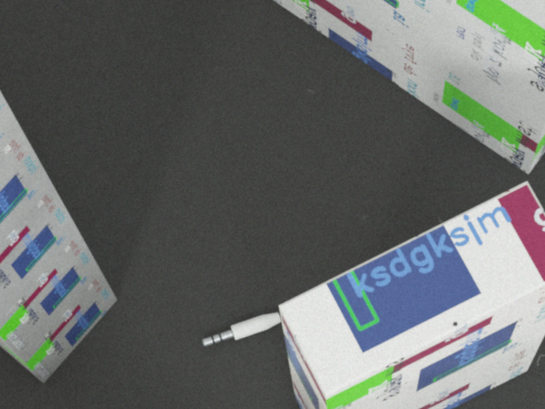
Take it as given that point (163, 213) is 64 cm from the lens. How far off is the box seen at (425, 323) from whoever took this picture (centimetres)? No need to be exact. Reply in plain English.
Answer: The depth of the box seen at (425, 323) is 48 cm.
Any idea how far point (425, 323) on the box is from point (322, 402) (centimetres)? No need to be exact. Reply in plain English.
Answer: A string stretched from point (425, 323) on the box to point (322, 402) would measure 4 cm.
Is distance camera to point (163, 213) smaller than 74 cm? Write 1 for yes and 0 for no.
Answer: 1
